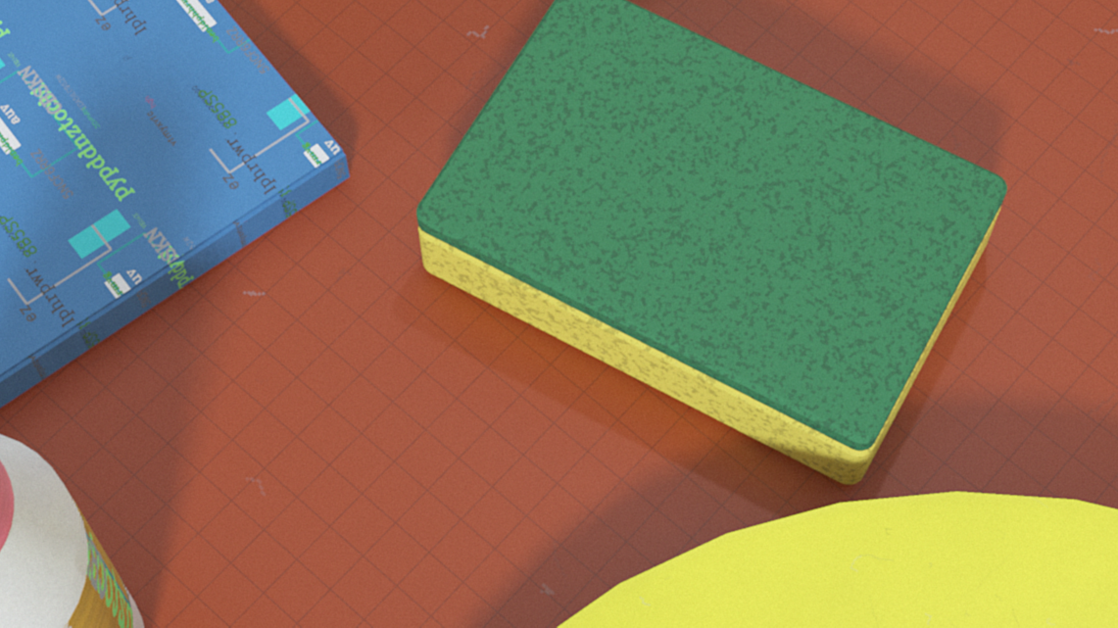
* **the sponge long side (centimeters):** 10.4
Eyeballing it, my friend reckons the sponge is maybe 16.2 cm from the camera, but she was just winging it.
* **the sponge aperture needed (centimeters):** 7.1
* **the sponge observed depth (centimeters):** 43.8
